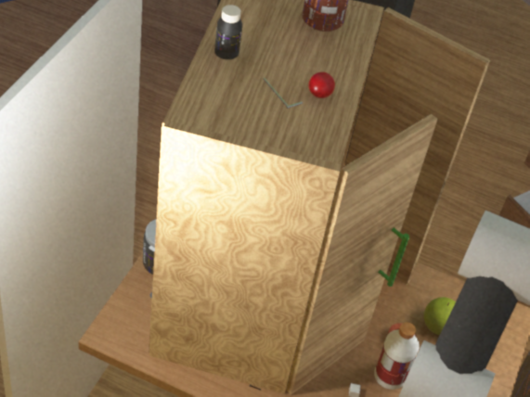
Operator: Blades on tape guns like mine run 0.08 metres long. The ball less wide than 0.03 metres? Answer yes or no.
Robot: No
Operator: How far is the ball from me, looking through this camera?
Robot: Somewhere near 1.57 metres.
